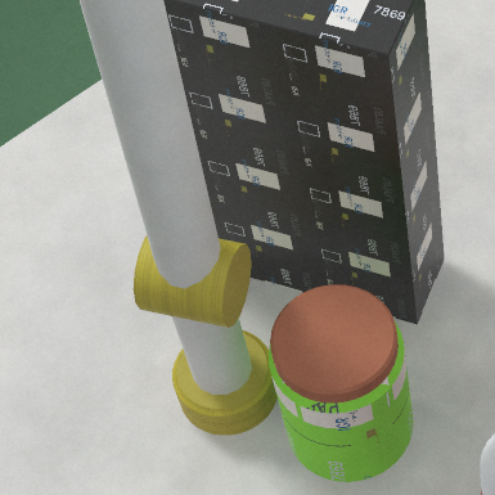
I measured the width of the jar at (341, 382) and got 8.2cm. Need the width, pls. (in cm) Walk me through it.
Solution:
Real size = 8.2 cm (as stated)
There's nothing to calculate: the width is 8.2 cm.
